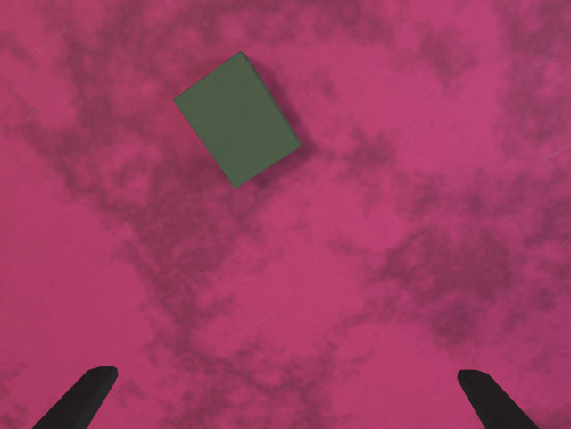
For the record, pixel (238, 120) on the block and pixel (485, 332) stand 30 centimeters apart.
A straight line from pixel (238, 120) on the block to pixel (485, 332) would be 30 centimeters long.
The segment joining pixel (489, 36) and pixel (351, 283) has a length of 23 centimeters.
